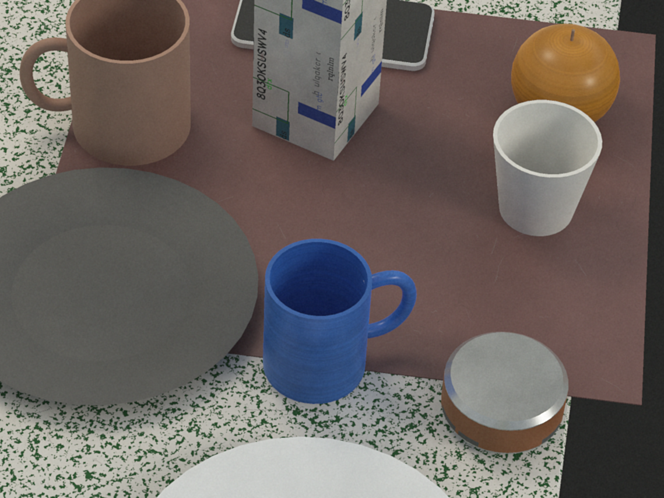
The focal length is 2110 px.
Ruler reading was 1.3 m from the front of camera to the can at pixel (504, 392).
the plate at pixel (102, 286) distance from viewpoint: 1.38 m
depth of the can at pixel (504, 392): 1.3 m
